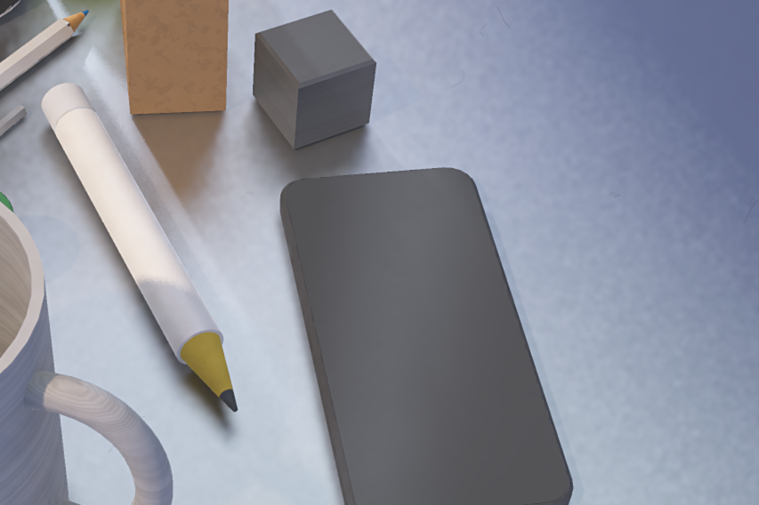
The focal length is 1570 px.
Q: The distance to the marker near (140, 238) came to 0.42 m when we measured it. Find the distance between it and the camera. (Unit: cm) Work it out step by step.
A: Depth: about 42.0 cm (from the question)
Answer: 42.0 cm
